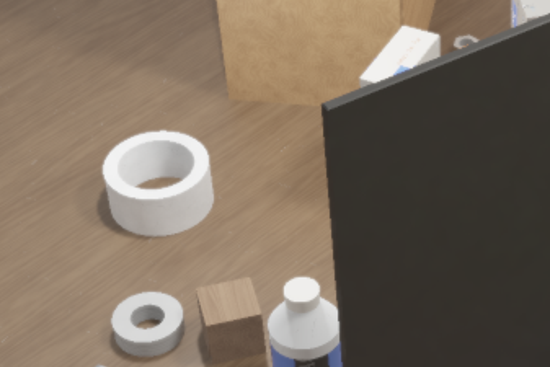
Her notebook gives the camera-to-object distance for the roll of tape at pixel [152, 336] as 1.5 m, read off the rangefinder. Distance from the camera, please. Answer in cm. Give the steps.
Distance ~ 150.0 cm (your figure)
No estimate is needed, so the answer is 150.0 cm.
